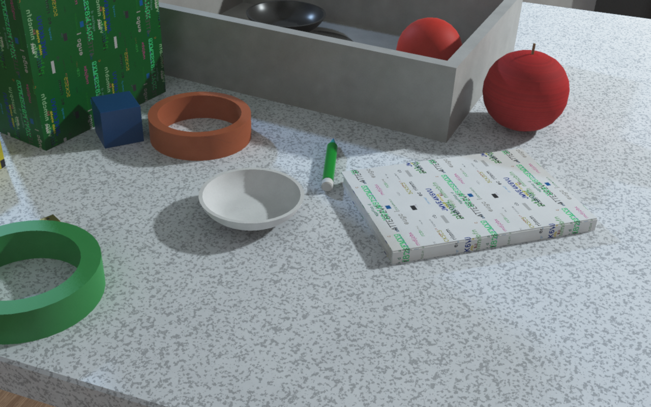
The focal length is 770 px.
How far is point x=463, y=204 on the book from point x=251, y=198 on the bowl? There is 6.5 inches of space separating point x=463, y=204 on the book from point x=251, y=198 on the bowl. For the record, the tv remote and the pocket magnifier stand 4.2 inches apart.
6.5 inches

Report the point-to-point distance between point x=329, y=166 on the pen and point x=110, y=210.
7.1 inches

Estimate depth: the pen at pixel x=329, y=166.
25.1 inches

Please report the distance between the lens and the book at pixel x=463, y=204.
23.4 inches

